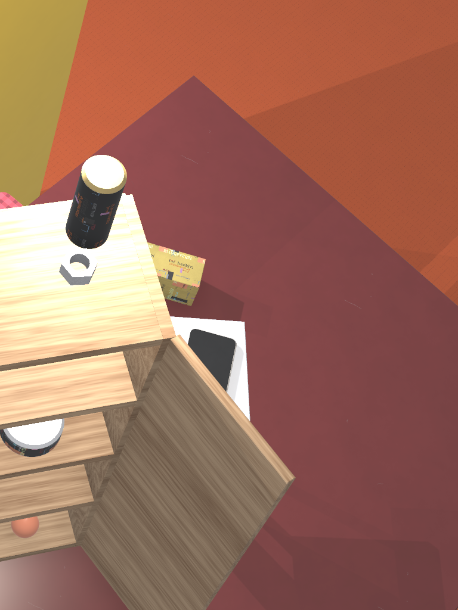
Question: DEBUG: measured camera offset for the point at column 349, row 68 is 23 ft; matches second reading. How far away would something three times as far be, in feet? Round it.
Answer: 69

